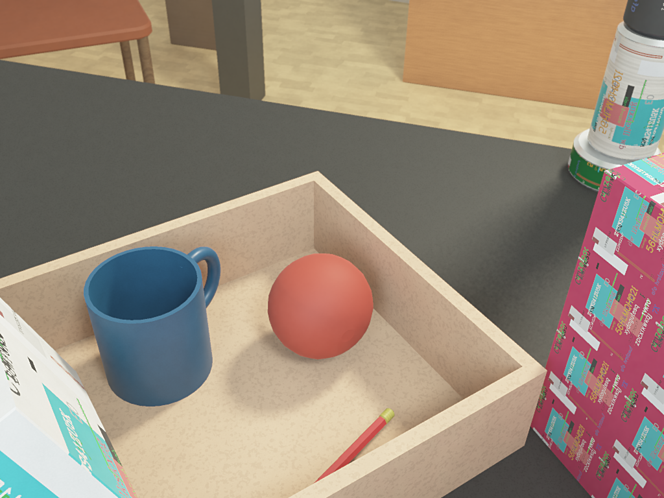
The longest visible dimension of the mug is 111 mm.
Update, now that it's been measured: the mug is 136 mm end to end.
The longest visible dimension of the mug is 136 mm.
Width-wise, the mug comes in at 94 mm.
